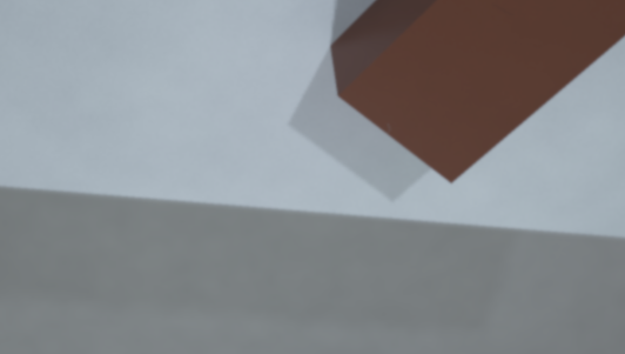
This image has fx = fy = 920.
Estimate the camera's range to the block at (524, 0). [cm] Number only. 23.7
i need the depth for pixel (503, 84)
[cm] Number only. 25
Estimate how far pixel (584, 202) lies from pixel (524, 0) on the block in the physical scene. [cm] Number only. 10
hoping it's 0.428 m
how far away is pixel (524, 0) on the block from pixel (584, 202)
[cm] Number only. 10
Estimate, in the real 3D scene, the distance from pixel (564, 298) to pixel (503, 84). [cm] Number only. 141.1
